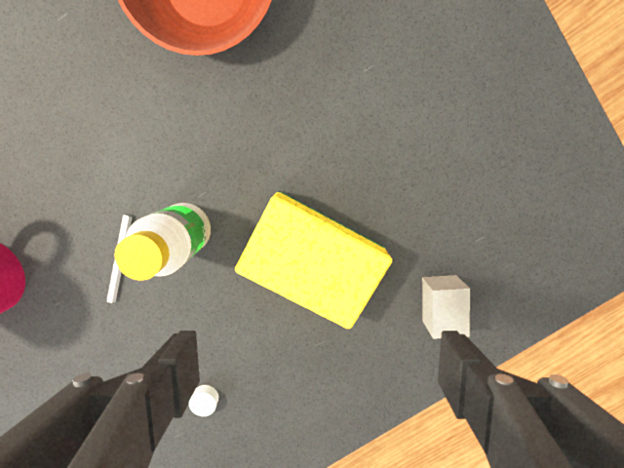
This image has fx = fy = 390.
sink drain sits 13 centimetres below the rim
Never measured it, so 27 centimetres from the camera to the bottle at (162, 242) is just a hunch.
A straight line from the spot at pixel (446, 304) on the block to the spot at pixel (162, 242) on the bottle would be 22 centimetres long.
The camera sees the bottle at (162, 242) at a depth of 26 centimetres.
